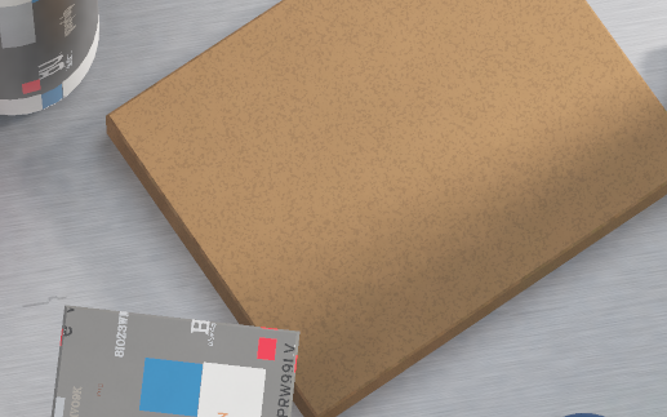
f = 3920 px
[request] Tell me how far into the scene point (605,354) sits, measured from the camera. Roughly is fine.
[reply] 117 cm
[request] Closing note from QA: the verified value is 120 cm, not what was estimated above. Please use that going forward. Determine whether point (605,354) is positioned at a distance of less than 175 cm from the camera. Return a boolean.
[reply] true
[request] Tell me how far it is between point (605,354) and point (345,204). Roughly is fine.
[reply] 9 cm
